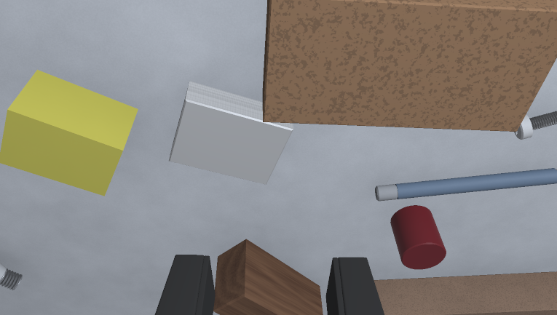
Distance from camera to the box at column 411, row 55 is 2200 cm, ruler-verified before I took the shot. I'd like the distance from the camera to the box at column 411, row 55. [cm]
I think there's been a mix-up: it looks like 20.7 cm, not 2200 cm.
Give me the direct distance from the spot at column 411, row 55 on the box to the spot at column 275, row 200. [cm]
15 cm
